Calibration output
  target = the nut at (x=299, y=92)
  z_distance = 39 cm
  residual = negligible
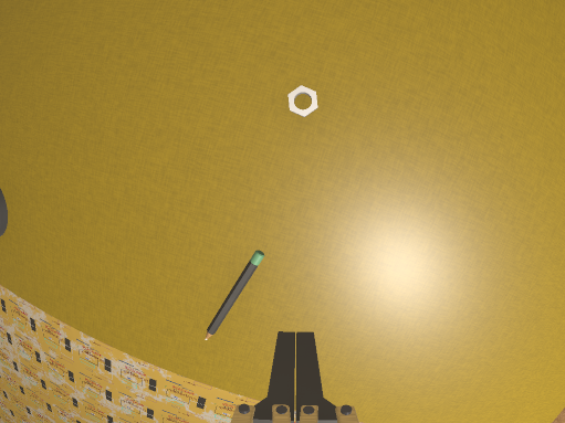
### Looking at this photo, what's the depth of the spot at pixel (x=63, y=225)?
47.9 cm.

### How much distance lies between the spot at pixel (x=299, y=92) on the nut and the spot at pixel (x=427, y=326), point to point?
41.2 cm.

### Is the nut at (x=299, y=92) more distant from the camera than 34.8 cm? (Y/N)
Y.

